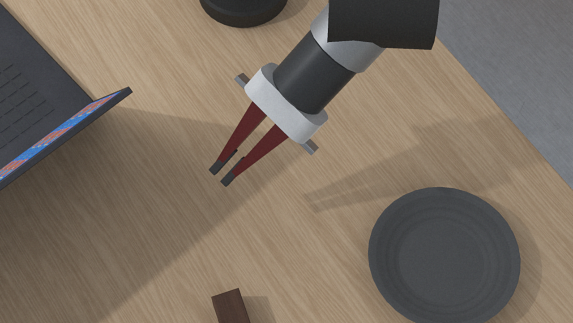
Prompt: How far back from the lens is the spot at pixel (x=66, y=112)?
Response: around 48 inches

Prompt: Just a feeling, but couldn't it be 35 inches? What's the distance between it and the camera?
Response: around 48 inches

